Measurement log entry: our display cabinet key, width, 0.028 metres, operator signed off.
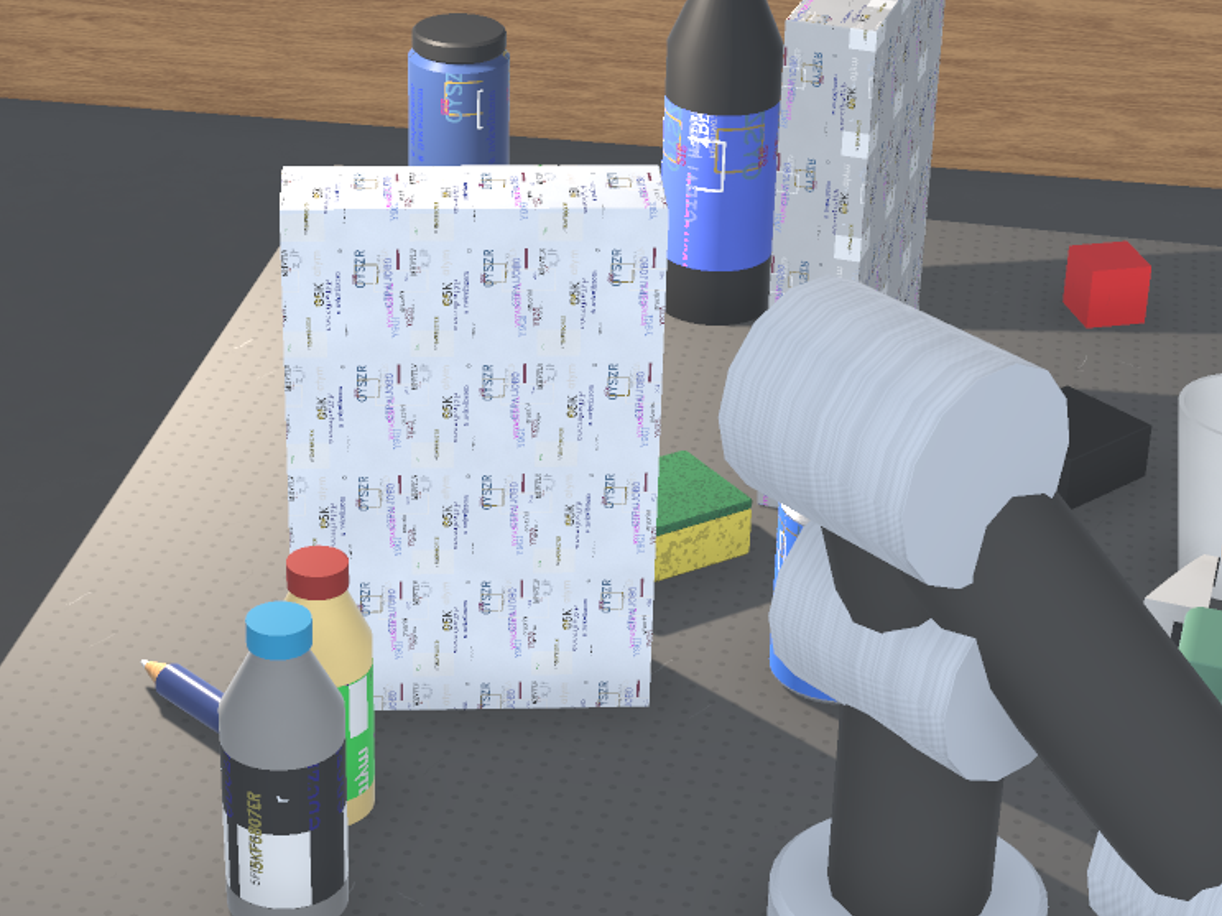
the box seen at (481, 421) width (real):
0.19 metres
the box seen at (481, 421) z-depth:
1.45 metres
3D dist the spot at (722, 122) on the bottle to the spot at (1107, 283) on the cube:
0.29 metres
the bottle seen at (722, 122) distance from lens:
1.88 metres
